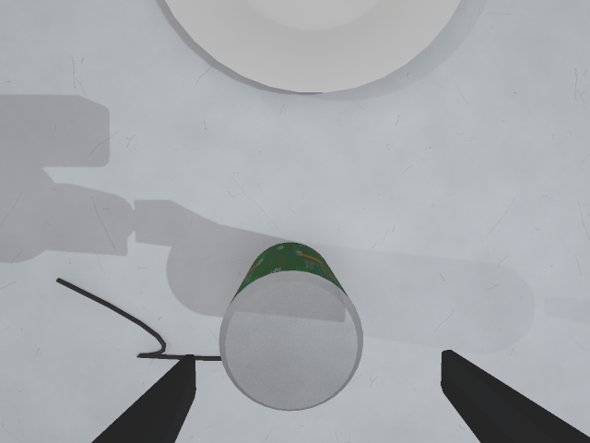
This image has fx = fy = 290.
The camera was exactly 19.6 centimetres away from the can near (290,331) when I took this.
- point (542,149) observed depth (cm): 34.5
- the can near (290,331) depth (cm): 19.6
